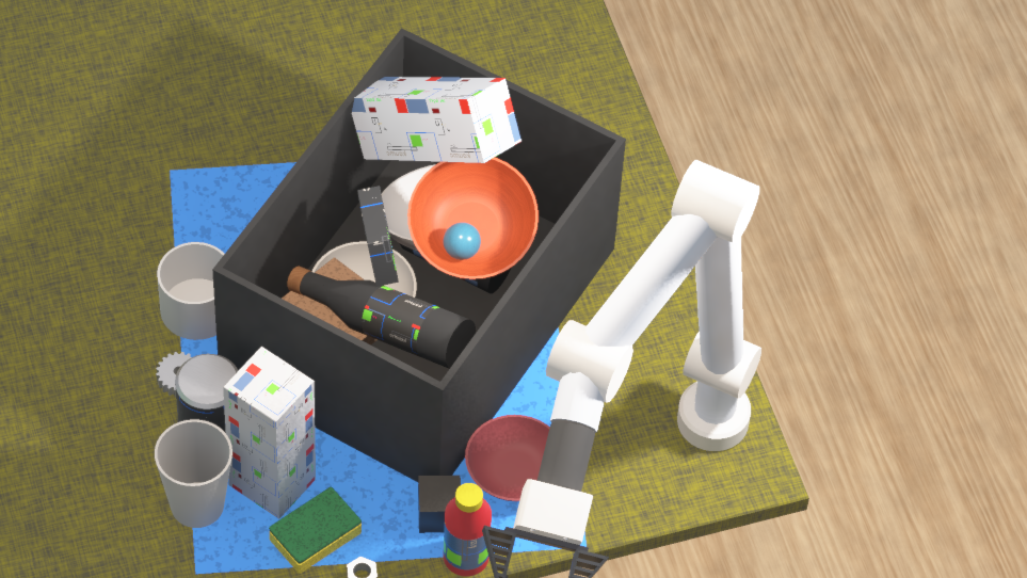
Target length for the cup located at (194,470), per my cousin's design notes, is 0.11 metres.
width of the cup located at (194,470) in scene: 0.08 metres
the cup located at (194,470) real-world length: 0.12 metres
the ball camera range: 4.08 metres
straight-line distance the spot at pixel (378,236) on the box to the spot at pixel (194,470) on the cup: 0.34 metres
